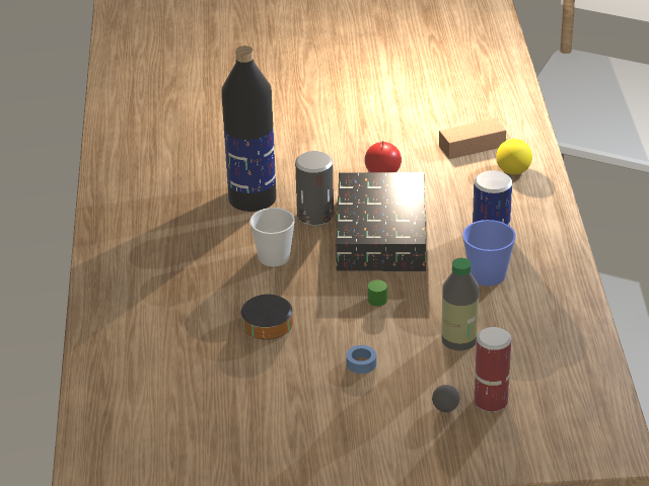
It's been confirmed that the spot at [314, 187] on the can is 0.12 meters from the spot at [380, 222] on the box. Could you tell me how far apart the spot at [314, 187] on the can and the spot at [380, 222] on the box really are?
That's given as 0.12 meters.
